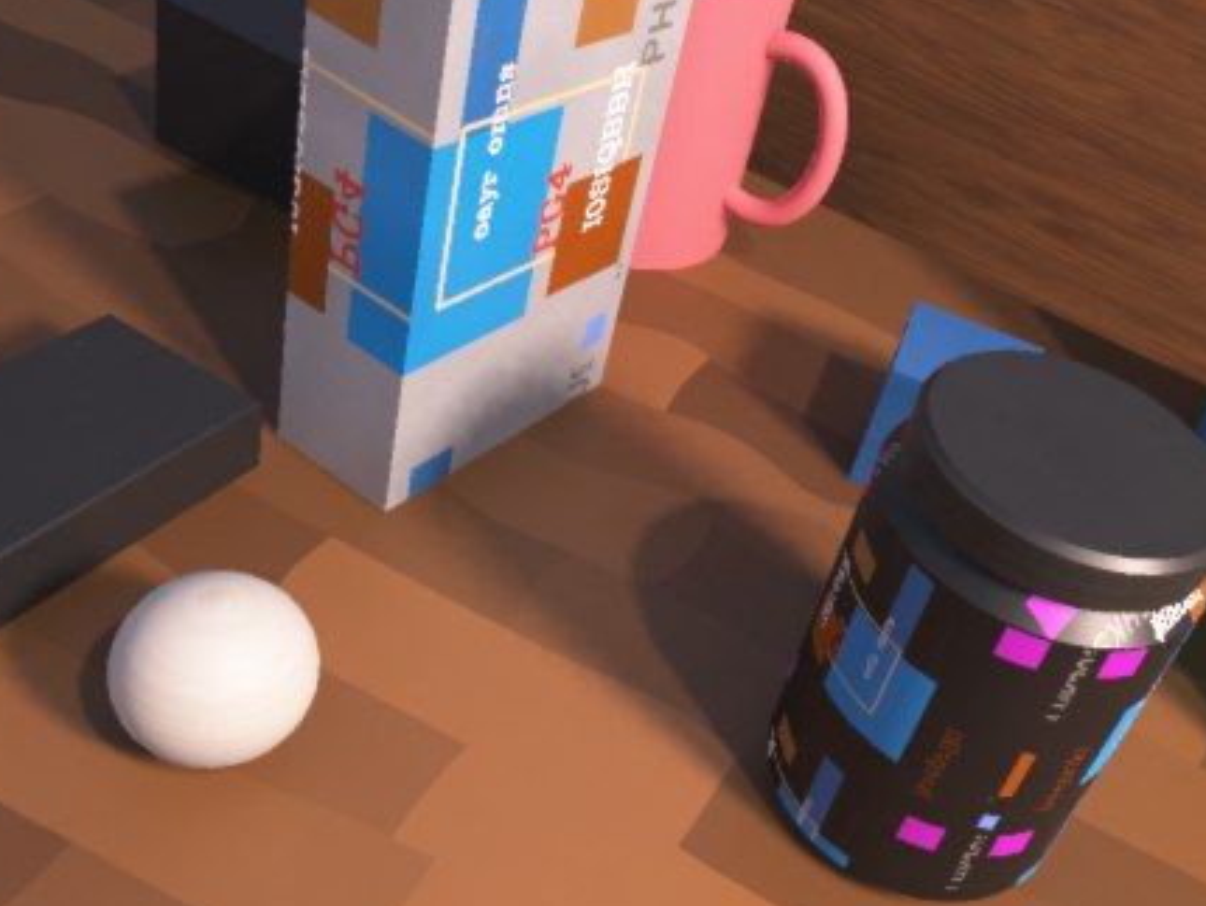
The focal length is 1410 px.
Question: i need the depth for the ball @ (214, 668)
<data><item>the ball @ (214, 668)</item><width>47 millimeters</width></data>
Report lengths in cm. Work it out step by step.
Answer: True span = 4.7 cm (from the question)
Edges: (122, 624), (302, 714)
Span in pixels = √((302 - 122)² + (714 - 624)²) = 201 px
Distance from the camera = focal length × true span / span in pixels = 1410 × 4.7 / 201 = 33.0 cm
